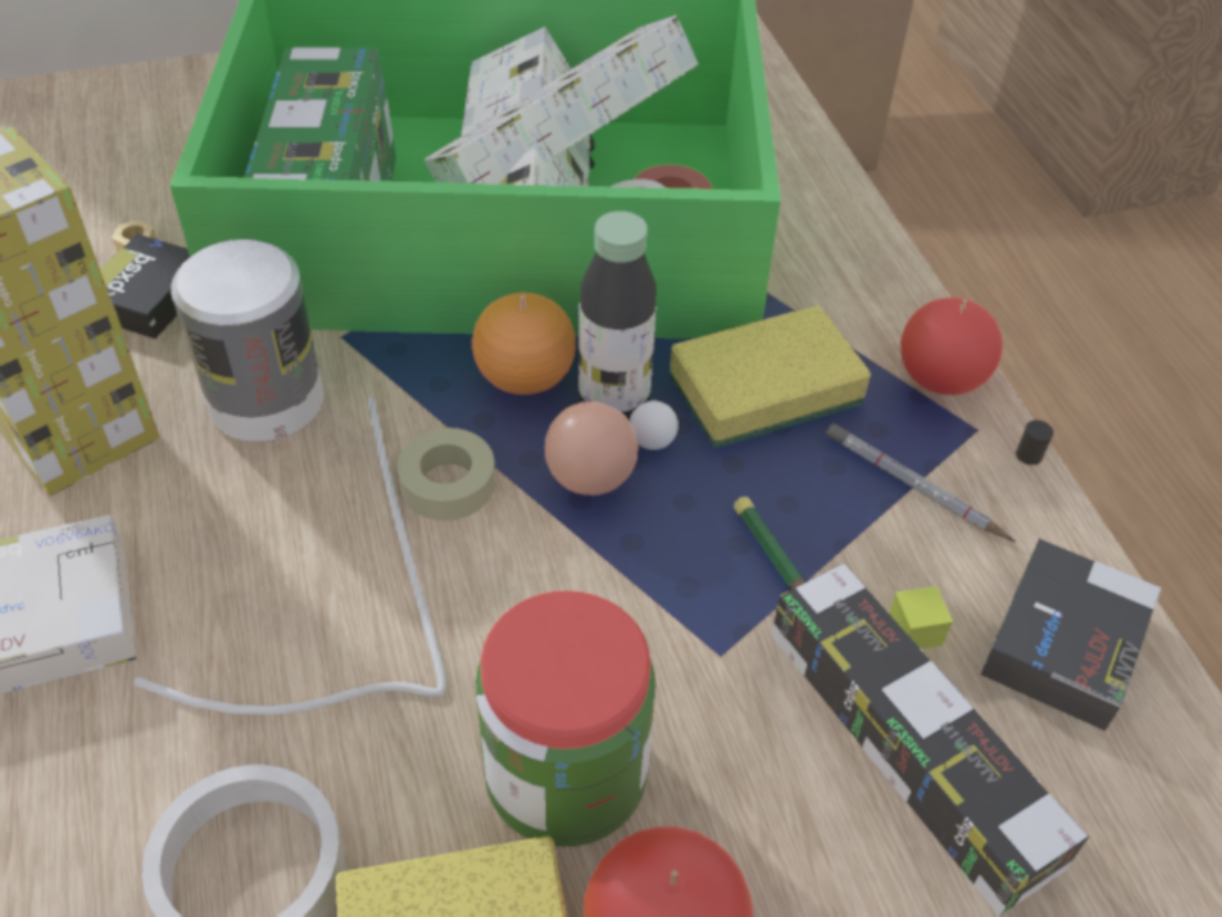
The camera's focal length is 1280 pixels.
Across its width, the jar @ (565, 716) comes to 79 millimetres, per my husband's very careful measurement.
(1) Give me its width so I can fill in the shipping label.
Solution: 79 millimetres.
